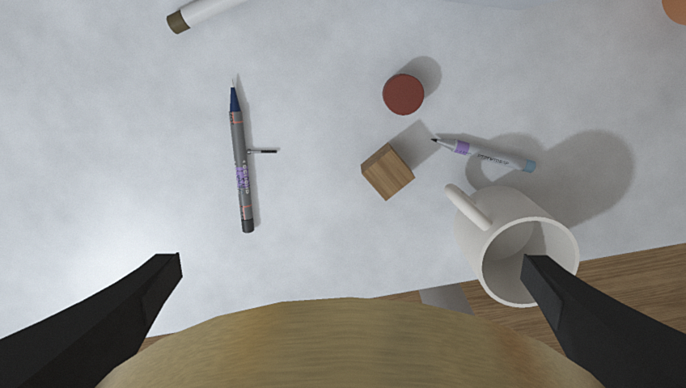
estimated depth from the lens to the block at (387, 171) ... 346 millimeters
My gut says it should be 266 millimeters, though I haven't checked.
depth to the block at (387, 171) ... 346 millimeters
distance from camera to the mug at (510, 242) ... 394 millimeters
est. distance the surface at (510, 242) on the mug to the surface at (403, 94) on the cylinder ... 171 millimeters
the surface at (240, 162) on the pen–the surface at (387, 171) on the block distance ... 125 millimeters
